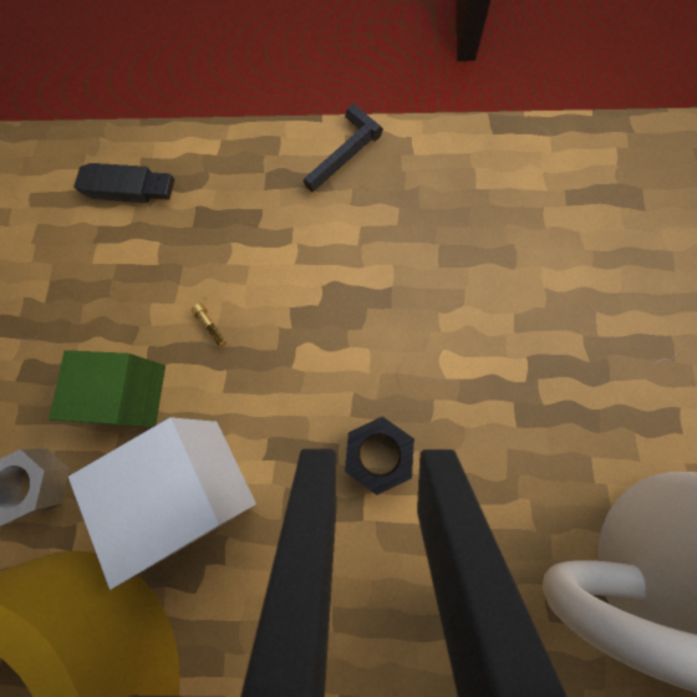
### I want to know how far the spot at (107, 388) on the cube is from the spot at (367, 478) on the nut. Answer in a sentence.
I get 10.5 centimetres.

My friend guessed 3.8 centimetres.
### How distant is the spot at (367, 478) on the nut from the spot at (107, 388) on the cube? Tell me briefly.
Close to 10.5 centimetres.

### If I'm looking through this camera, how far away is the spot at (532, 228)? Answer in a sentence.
I'd say 18 centimetres.

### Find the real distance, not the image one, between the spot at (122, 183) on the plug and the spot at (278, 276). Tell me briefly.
Around 9.2 centimetres, point to point.

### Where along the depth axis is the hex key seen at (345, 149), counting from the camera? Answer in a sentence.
It's about 18.9 centimetres away.

